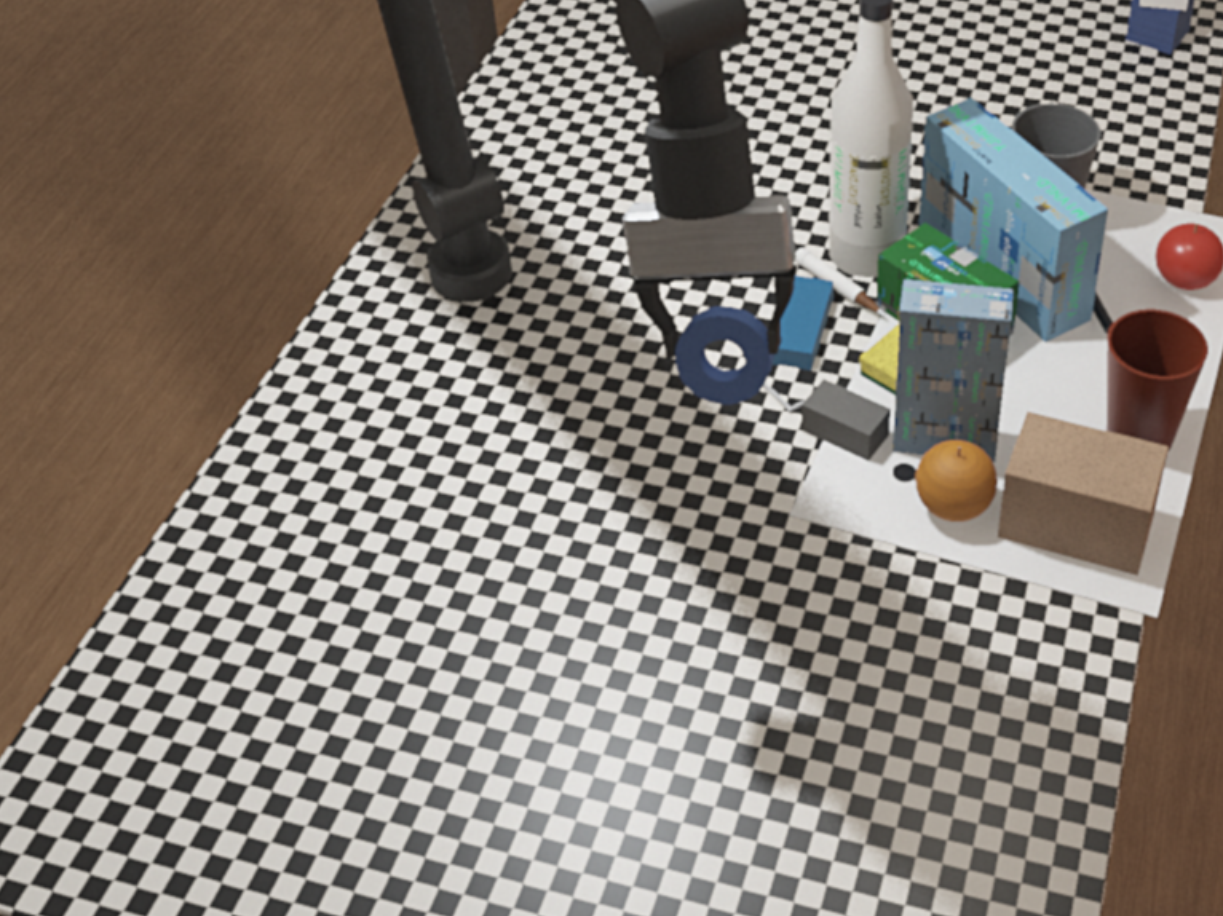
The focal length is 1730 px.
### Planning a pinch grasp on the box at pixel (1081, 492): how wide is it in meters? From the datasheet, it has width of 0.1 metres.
0.1

